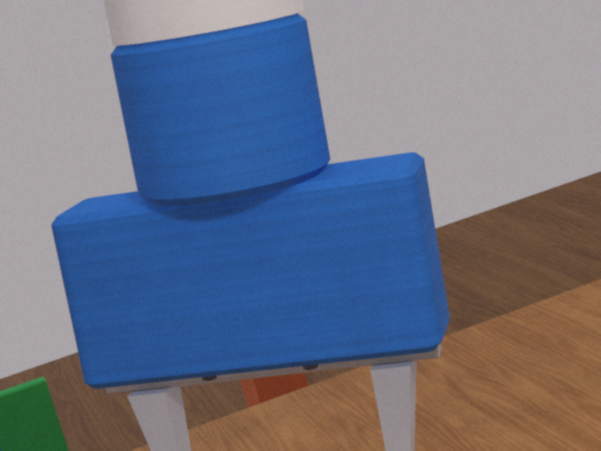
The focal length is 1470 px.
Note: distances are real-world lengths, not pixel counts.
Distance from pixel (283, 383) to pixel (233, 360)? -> Somewhere around 93.7 inches.
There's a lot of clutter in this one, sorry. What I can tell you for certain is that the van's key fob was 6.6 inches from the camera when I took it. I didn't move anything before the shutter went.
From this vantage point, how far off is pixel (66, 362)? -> I'd say 182.4 inches.
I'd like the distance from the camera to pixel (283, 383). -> Pixel (283, 383) sits about 111.7 inches away.
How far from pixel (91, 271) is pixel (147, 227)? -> Straight line: 1 inch.
